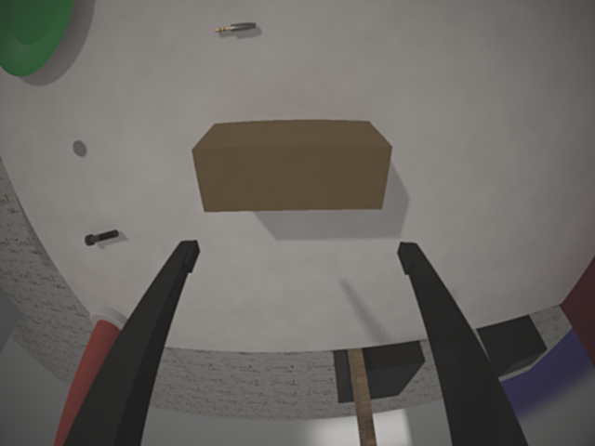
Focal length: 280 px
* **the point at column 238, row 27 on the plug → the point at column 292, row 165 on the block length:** 124 millimetres
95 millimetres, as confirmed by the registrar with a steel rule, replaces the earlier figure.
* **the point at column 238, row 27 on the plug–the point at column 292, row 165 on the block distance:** 95 millimetres
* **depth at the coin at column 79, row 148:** 179 millimetres
